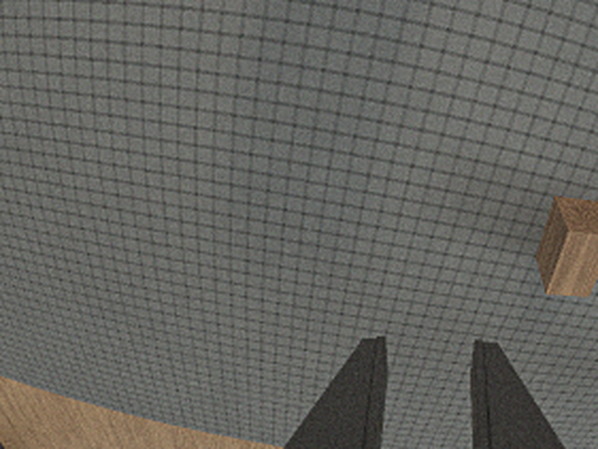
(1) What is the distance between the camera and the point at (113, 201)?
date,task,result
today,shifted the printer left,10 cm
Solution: ~33 cm
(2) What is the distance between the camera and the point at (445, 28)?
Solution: ~23 cm
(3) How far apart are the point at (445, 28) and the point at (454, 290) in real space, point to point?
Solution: ~17 cm
